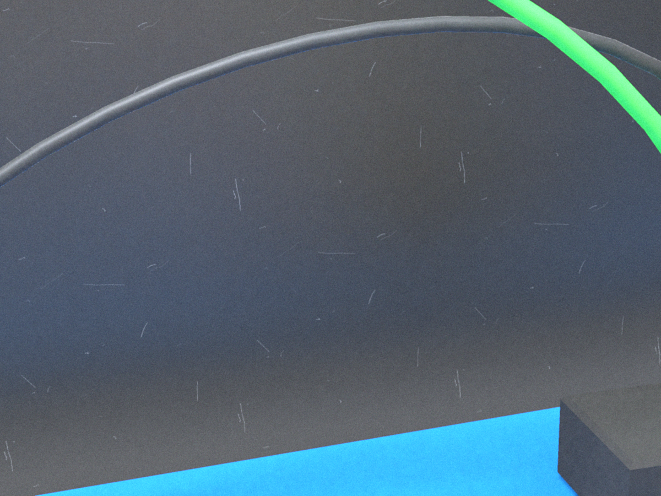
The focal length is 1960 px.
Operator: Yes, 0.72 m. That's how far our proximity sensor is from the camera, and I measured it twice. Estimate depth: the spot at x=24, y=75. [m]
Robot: Roughly 0.7 m
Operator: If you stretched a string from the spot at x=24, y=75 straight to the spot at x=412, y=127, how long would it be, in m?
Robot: Roughly 0.15 m
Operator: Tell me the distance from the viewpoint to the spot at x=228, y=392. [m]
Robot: Roughly 0.77 m
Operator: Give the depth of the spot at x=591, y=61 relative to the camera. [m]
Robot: Roughly 0.6 m
